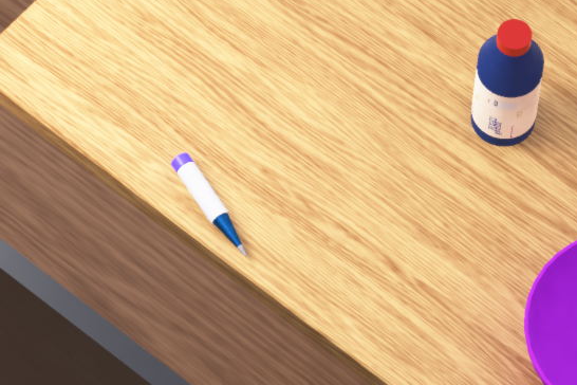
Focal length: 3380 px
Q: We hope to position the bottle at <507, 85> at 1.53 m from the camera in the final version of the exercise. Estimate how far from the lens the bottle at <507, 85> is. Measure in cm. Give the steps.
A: Actual span ≈ 5.7 cm
Edge pixels: (476, 77), (540, 87)
Span in the image = √((540 - 476)² + (87 - 77)²) = 65 px
Distance = focal length × actual span / span in the image = 3380 × 5.7 / 65 = 296.4 cm
